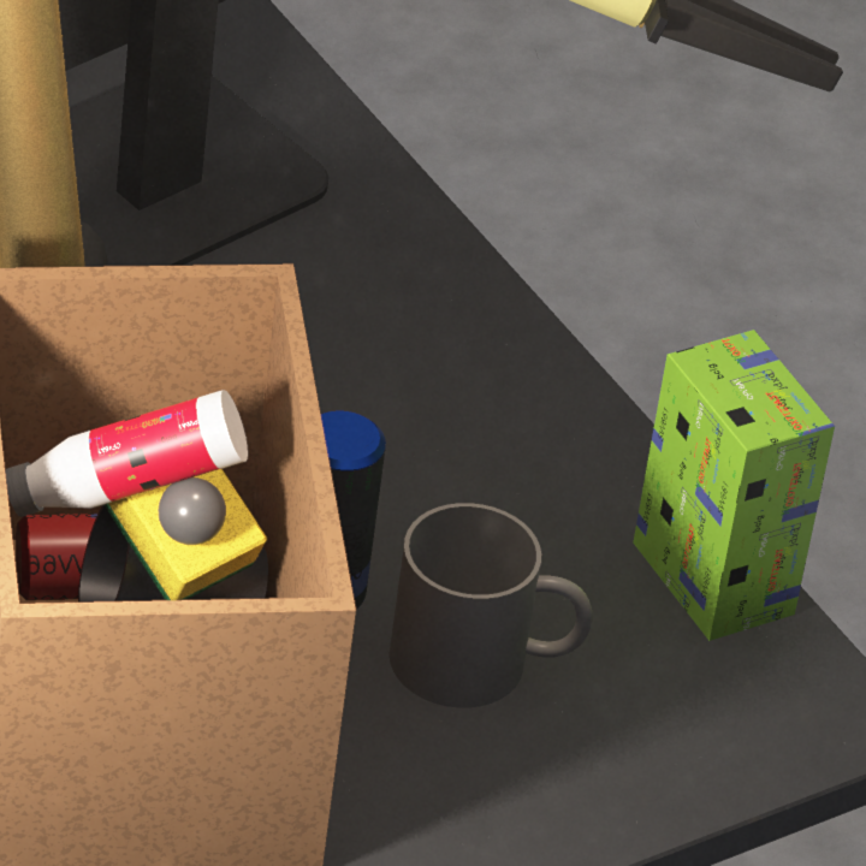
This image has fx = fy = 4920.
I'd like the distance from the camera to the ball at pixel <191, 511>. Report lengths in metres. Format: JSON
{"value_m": 2.88}

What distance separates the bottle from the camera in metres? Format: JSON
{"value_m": 2.87}

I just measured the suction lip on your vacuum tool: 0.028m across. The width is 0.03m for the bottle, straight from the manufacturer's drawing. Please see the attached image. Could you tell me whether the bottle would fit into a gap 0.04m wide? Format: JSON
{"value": true}

